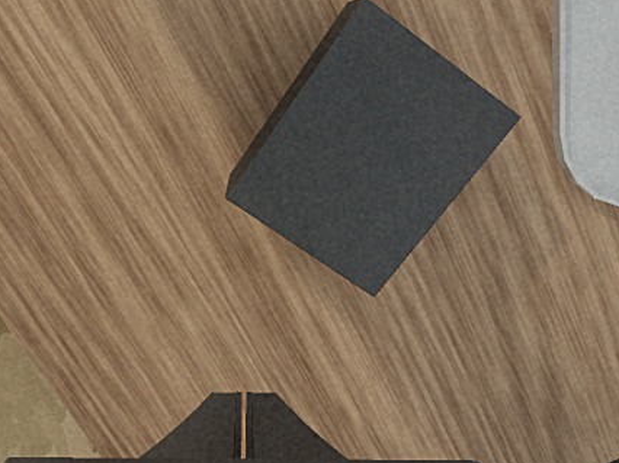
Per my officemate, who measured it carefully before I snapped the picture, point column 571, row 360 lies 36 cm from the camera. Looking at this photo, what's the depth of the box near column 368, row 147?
roughly 27 cm
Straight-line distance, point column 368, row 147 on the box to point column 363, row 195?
roughly 2 cm
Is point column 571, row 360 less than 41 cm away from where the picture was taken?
yep
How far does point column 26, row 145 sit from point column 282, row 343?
roughly 17 cm
